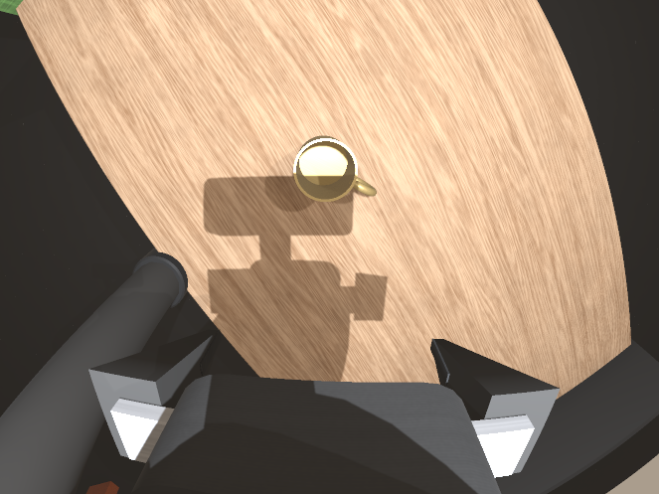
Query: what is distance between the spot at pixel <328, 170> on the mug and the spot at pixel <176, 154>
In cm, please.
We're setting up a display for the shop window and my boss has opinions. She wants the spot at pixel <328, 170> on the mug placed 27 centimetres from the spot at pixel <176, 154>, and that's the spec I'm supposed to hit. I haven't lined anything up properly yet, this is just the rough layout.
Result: 21.6 cm
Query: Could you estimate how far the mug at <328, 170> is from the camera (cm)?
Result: 49.2 cm
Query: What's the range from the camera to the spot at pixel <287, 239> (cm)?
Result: 52.6 cm
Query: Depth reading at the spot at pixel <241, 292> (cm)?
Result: 55 cm
